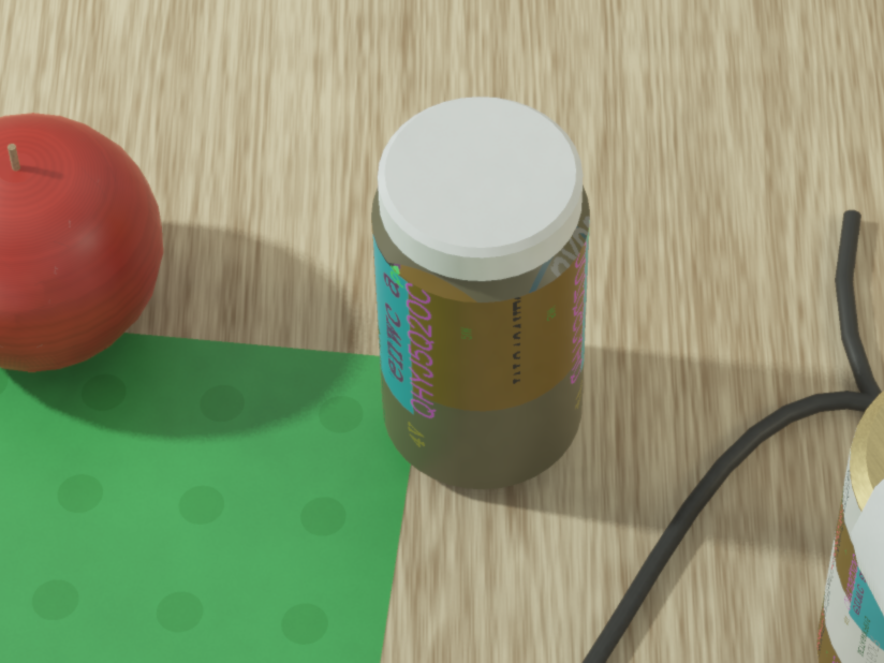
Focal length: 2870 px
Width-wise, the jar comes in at 6.2 cm.
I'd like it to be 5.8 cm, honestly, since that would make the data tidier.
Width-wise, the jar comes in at 6.2 cm.
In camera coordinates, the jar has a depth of 81.8 cm.
